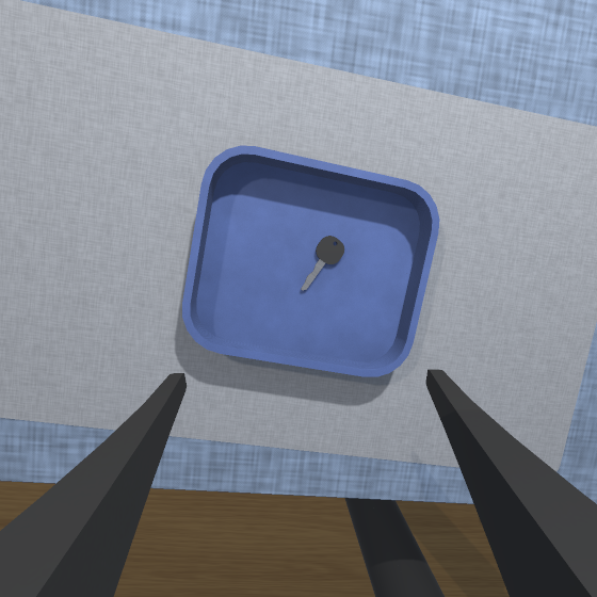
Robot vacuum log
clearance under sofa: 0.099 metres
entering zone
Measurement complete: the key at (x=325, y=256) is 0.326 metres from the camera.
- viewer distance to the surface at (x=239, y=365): 0.339 metres
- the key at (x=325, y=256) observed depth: 0.326 metres
